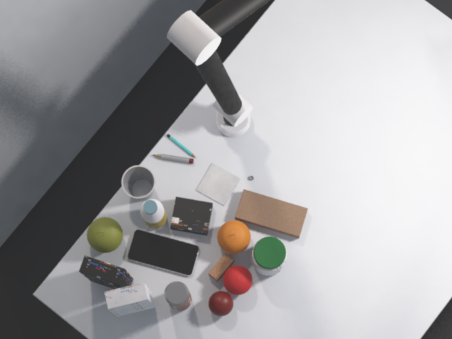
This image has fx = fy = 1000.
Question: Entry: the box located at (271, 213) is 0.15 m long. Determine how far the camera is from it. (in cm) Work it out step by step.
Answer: True span ≈ 15.0 cm, as given
Endpoints: (239, 204), (303, 223)
Span in the image = √((303 - 239)² + (223 - 204)²) = 67 px
Distance from the camera = focal length × true span / span in the image = 1000 × 15.0 / 67 = 223.9 cm
